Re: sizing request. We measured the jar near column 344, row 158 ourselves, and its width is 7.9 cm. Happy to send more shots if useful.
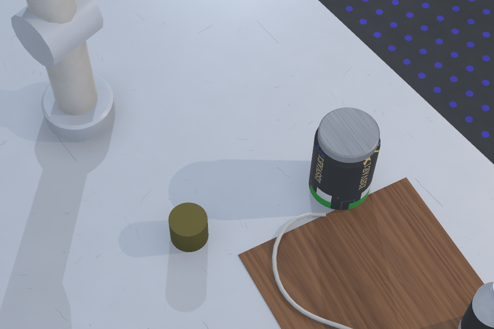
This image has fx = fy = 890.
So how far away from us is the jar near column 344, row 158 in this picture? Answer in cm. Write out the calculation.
Actual span ≈ 7.9 cm (from the question)
Opposite edges: (313, 151), (375, 166)
Apparent span = √((375 - 313)² + (166 - 151)²) = 64 px
Depth = focal length × actual span / apparent span = 890 × 7.9 / 64 = 109.9 cm
